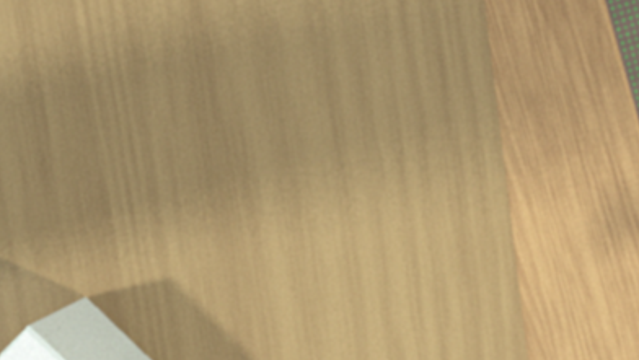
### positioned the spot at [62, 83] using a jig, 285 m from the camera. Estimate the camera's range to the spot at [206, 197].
281 millimetres

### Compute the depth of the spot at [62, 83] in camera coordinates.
About 285 millimetres, going by the photo. Is 285 m a typo?

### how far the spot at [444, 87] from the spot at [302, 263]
82 millimetres

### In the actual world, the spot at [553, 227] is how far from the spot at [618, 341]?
49 millimetres

